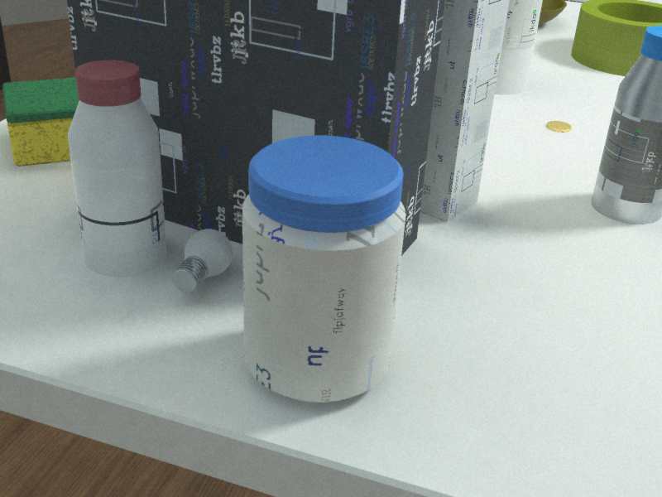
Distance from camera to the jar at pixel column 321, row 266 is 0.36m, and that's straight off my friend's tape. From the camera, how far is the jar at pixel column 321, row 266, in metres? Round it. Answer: 0.36m
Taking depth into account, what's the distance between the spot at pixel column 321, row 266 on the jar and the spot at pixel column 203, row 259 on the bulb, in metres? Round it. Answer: 0.14m
